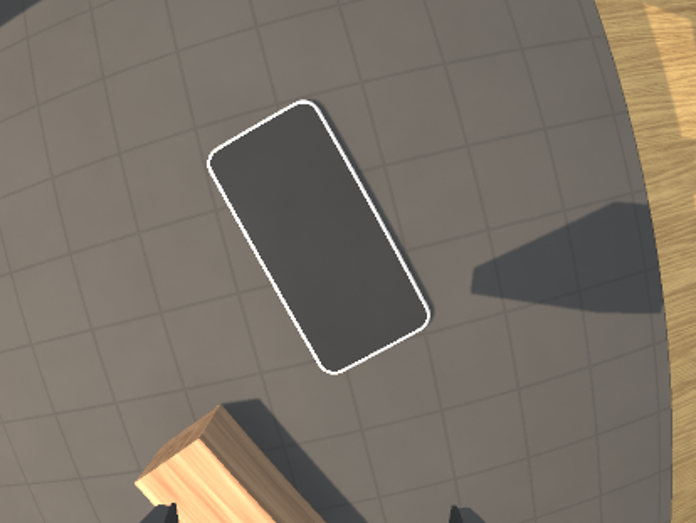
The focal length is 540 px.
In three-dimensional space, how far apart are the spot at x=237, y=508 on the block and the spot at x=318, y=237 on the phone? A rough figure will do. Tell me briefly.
About 16 centimetres.
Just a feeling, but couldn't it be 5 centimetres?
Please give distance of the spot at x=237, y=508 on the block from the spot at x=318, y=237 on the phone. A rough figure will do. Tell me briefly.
16 centimetres
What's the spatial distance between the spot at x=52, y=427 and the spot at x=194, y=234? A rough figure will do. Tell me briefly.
I'd say 18 centimetres.
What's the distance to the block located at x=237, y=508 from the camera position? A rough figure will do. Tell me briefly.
27 centimetres.
